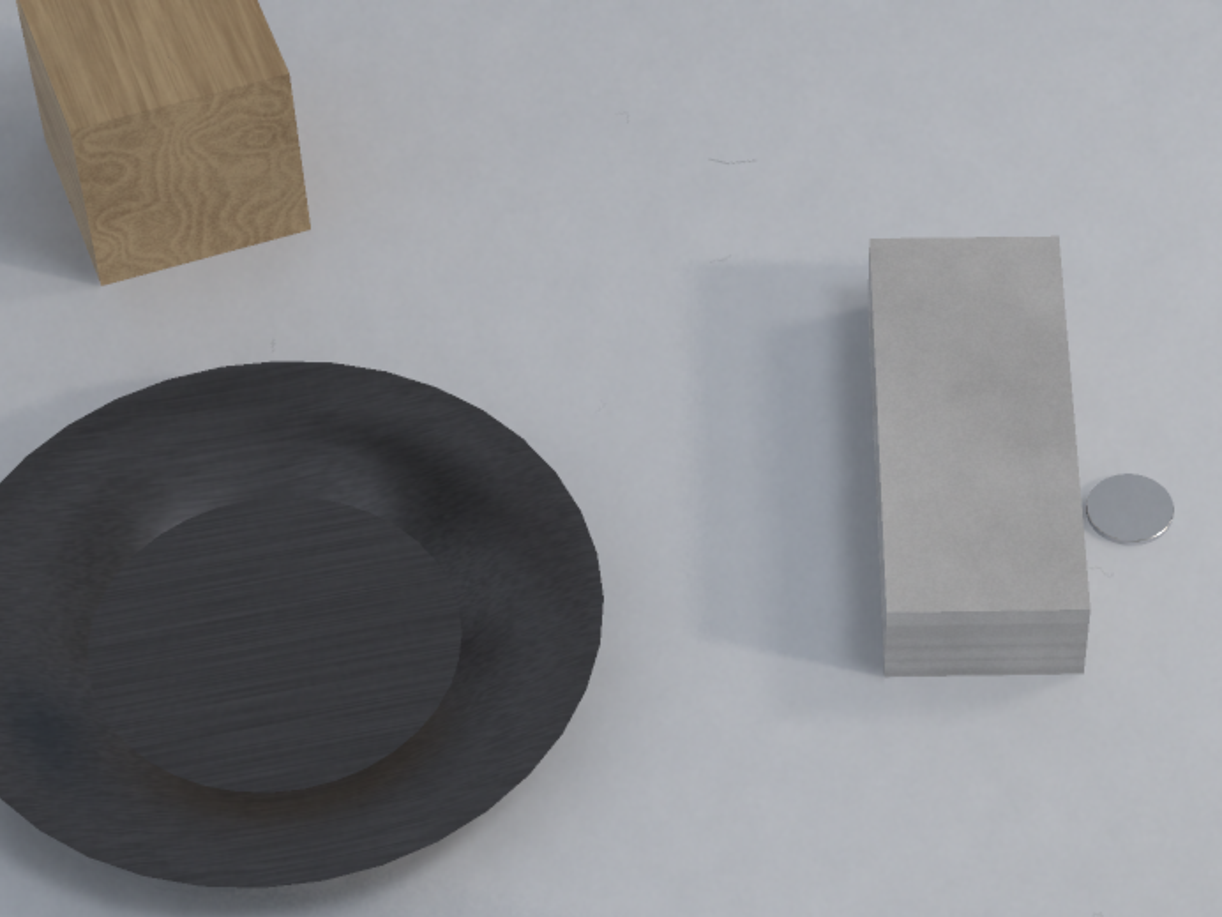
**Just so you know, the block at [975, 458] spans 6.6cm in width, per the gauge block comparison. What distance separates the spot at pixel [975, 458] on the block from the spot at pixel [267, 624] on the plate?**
Approx. 23.7cm

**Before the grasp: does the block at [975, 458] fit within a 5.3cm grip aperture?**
No

